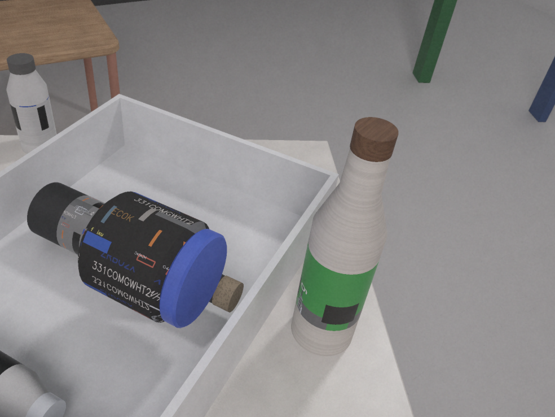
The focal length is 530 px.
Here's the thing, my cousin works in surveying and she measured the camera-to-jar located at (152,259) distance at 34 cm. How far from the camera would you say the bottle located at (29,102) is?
54 cm.

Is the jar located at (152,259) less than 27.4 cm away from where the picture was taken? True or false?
False.

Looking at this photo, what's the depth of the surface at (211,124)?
177.9 cm.

